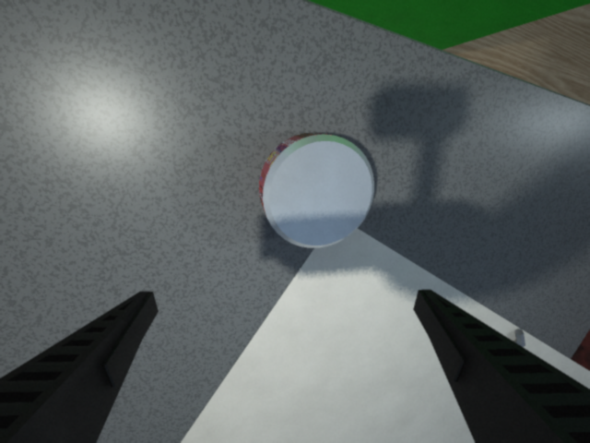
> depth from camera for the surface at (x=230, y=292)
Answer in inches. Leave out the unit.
9.8
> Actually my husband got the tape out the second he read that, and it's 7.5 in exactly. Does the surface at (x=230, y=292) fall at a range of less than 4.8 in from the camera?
Nope
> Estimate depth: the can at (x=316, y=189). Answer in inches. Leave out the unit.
5.9
